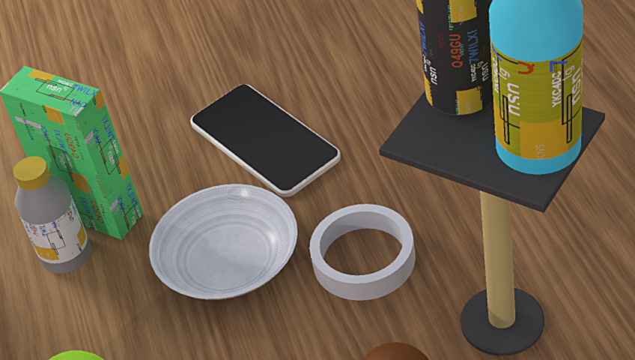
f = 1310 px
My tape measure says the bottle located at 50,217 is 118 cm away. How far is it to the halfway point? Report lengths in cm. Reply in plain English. Going by the figure you gave, it's 59 cm.
